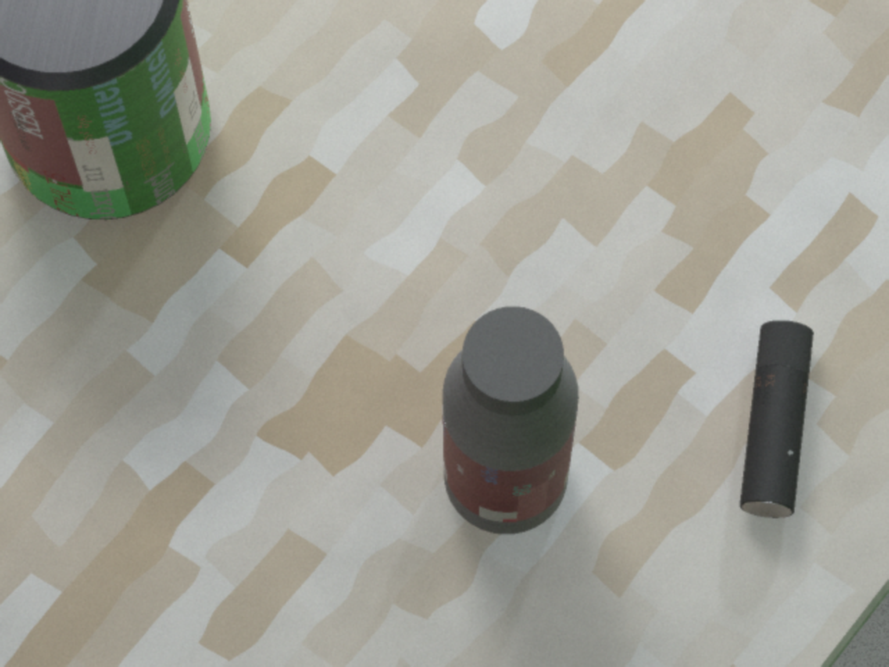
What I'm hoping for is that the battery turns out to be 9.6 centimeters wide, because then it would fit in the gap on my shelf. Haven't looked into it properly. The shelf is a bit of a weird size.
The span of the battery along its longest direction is 6.7 centimeters.
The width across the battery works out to 1.8 centimeters.
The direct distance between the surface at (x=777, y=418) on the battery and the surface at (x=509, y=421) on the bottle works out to 12.5 centimeters.
